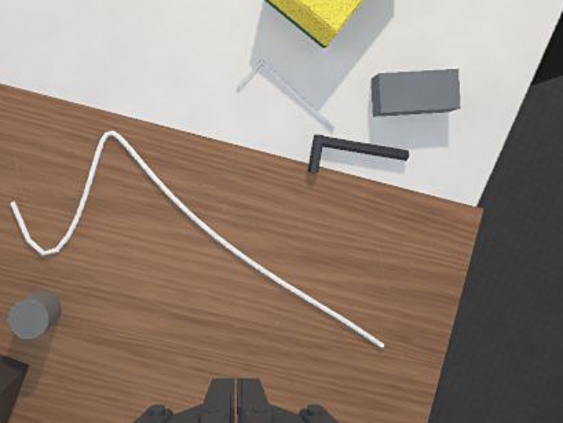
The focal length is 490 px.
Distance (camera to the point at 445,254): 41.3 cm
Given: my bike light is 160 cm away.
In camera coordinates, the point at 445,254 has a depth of 41.3 cm.
